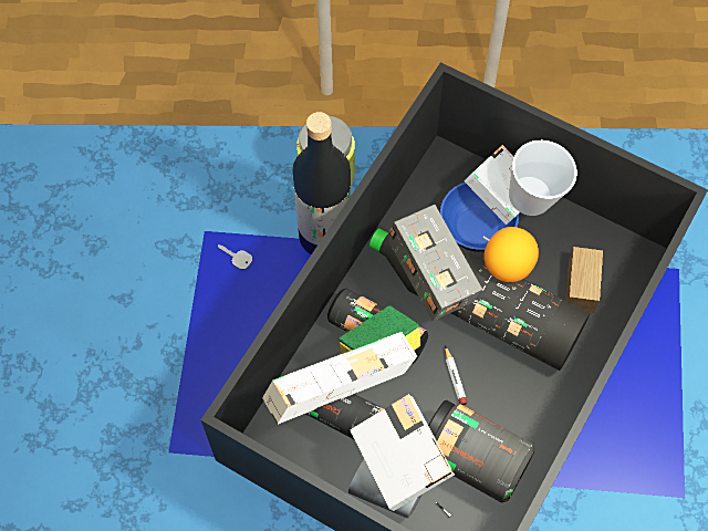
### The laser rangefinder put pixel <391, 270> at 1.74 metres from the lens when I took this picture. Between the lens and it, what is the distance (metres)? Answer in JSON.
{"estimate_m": 1.74}

